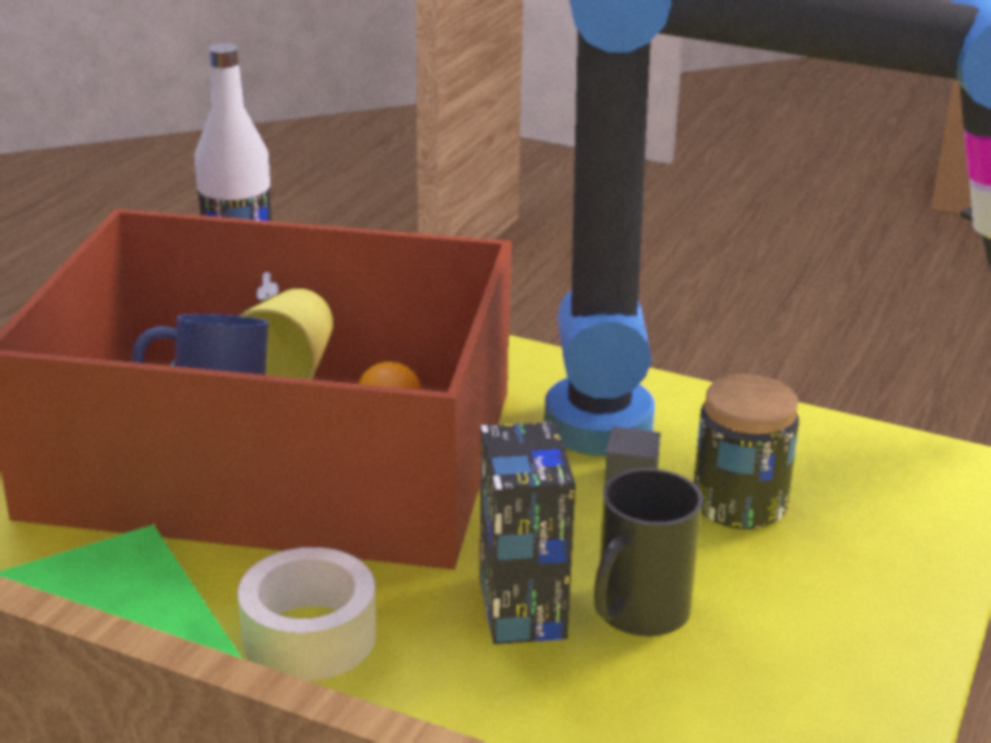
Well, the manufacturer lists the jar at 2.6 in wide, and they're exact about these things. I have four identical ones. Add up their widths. 10.4 in
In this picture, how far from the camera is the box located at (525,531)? Approximately 35.4 in
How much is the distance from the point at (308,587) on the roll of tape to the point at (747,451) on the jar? Approximately 12 in
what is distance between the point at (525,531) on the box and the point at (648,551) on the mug Approximately 3.1 in
